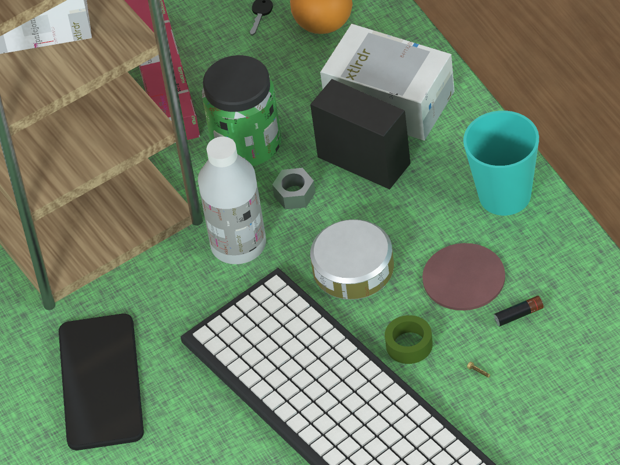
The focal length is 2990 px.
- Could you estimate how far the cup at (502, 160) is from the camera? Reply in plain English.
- The distance between the lens and the cup at (502, 160) is 3.15 meters.
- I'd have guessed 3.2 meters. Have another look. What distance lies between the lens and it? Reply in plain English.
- Along the camera's viewing axis, the cup at (502, 160) is 3.15 meters out.
